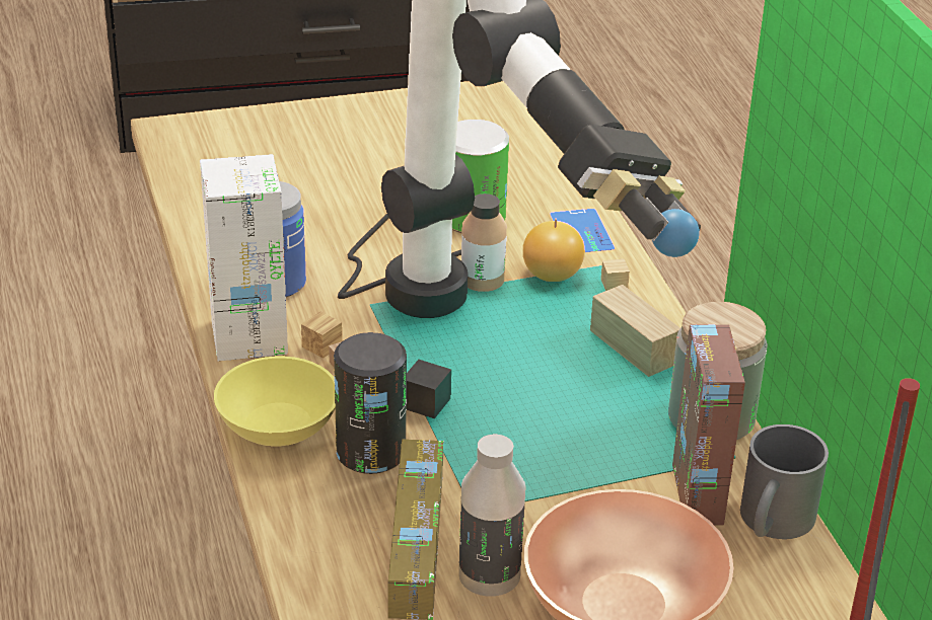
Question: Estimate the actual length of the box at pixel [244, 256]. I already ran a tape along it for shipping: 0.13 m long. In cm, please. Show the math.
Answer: Actual size ≈ 13.0 cm (as stated)
Answer: 13.0 cm
